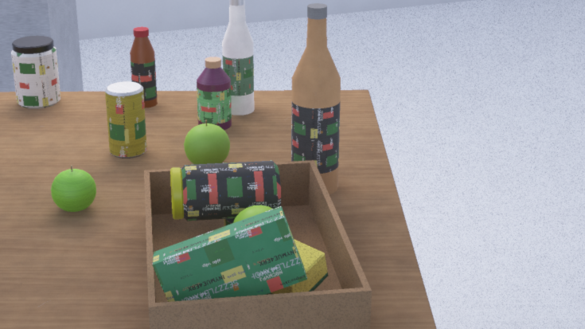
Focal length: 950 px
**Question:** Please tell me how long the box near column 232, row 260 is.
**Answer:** about 6.5 in

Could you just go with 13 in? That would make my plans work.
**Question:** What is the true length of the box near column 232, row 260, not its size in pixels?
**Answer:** about 6.5 in

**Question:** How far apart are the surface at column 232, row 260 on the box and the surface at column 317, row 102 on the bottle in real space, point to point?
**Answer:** about 16.1 in

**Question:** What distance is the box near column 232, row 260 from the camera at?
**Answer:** about 43.8 in

